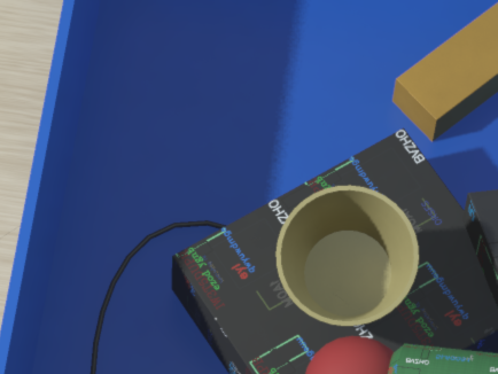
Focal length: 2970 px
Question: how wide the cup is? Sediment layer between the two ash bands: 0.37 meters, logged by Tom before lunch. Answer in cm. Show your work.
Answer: Distance from the camera ≈ 190.5 cm
Edges: (277, 255), (418, 255)
Apparent size = 418 - 277 = 141 px
Actual size = distance from the camera · apparent size / focal length = 190.5 · 141 / 2970 = 9.0 cm
